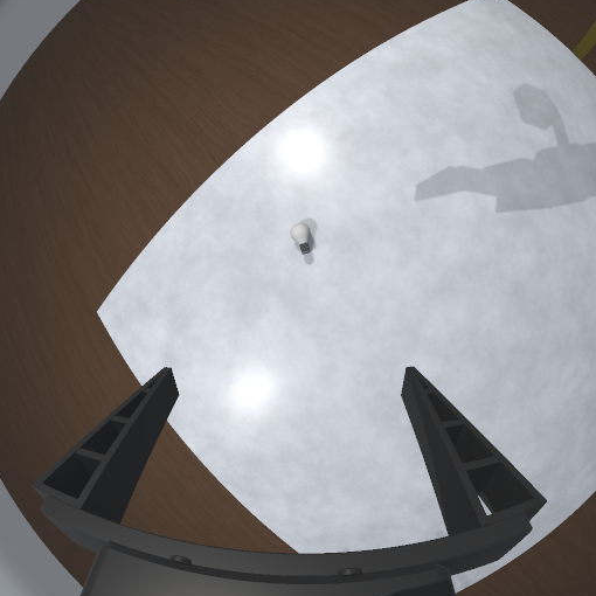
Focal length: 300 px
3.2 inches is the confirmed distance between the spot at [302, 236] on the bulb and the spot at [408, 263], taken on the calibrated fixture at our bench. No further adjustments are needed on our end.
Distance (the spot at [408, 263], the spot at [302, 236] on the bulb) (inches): 3.2
